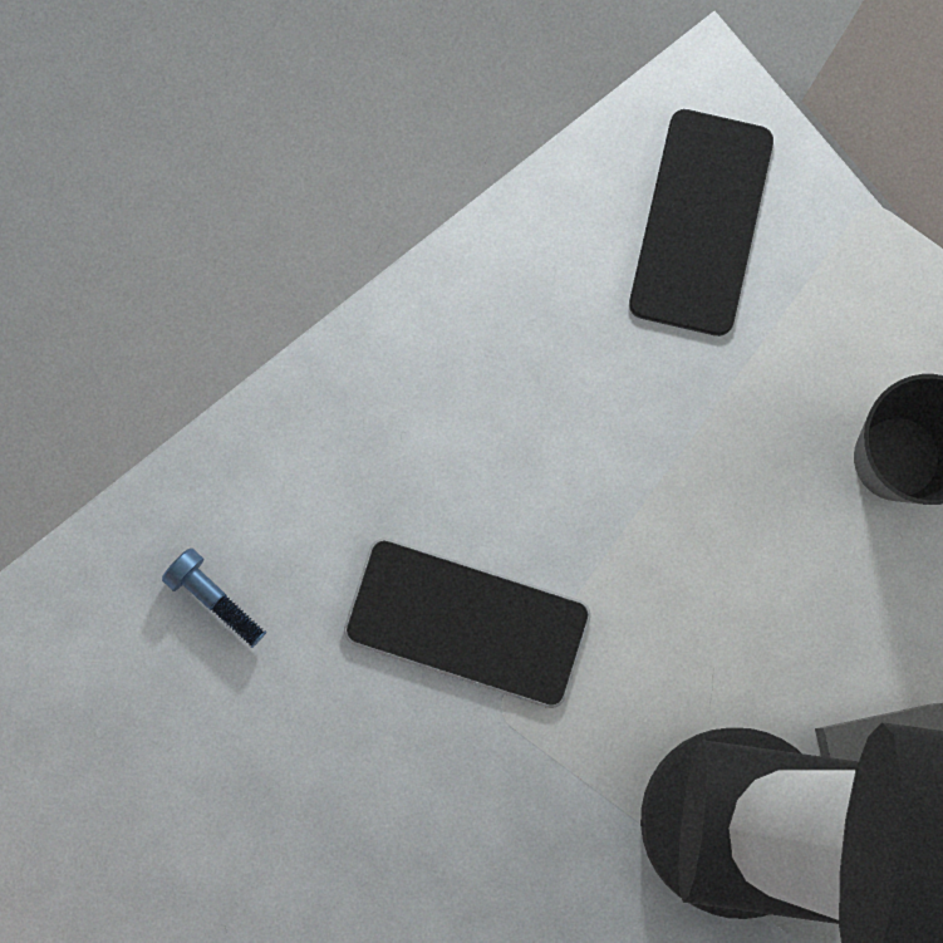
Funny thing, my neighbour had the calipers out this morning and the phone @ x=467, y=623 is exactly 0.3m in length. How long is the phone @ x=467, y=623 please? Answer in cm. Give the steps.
Physical size = 30.0 cm (your figure)
Answer: 30.0 cm
